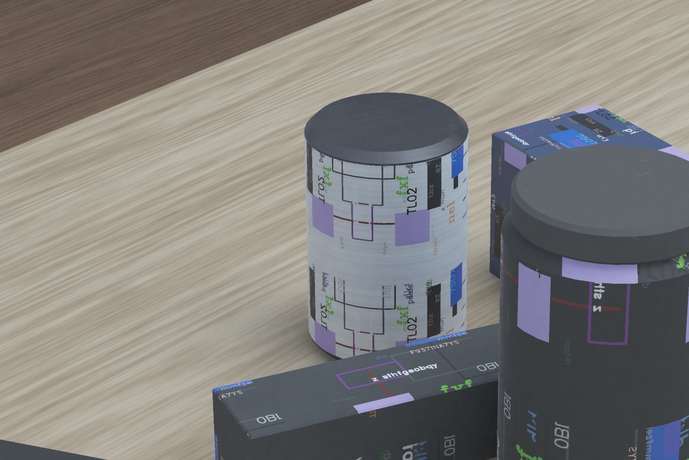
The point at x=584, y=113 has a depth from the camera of 113.8 cm.
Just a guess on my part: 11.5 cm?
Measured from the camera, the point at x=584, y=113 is 113.8 cm away.
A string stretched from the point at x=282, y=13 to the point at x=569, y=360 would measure 226.5 cm.
